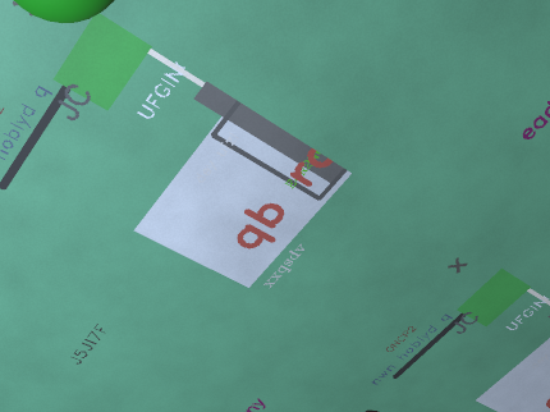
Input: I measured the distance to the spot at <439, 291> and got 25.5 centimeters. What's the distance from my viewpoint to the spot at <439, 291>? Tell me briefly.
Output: From what you told me, 25.5 centimeters.
